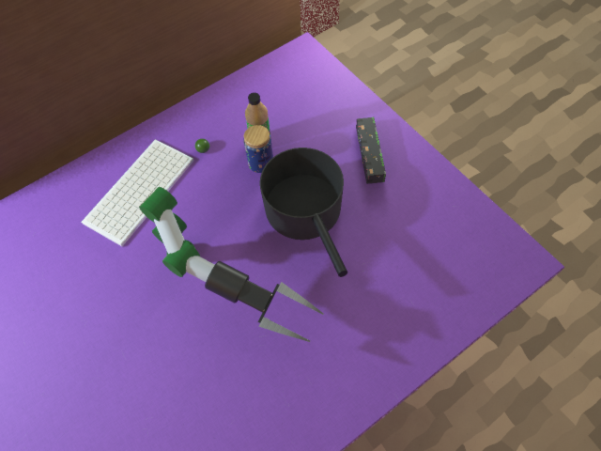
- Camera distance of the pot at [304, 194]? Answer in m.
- 1.42 meters
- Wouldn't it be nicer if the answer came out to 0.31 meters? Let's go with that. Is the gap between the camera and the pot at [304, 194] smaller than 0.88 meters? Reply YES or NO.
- NO
